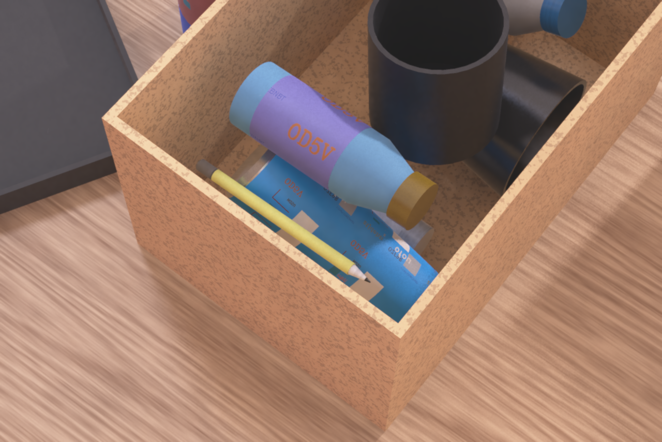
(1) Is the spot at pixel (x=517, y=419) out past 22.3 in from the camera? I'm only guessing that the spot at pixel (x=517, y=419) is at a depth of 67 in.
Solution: yes
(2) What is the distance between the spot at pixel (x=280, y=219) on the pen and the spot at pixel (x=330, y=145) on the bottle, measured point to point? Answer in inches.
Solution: 2.2 in
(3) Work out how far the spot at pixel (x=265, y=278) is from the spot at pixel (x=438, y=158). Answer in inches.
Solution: 5 in
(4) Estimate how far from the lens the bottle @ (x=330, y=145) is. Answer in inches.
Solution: 30.5 in
